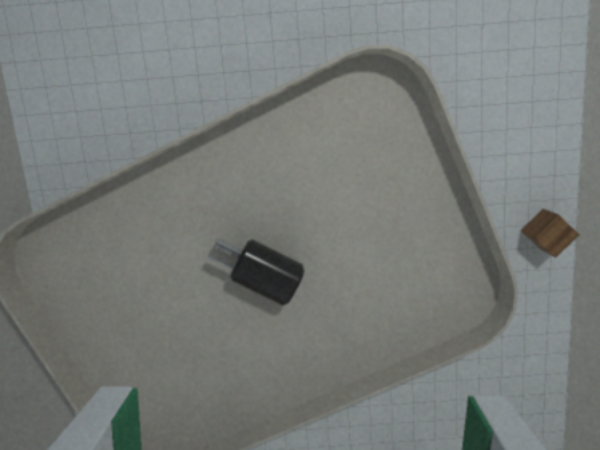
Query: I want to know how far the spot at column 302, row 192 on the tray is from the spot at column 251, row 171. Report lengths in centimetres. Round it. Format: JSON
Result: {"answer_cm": 4}
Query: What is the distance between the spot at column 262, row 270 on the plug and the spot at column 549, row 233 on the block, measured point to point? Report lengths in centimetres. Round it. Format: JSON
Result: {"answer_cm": 19}
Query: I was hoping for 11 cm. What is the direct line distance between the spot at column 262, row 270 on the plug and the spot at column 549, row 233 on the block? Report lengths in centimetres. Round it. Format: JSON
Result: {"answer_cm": 19}
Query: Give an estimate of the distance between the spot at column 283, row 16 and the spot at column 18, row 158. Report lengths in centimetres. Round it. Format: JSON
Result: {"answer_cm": 20}
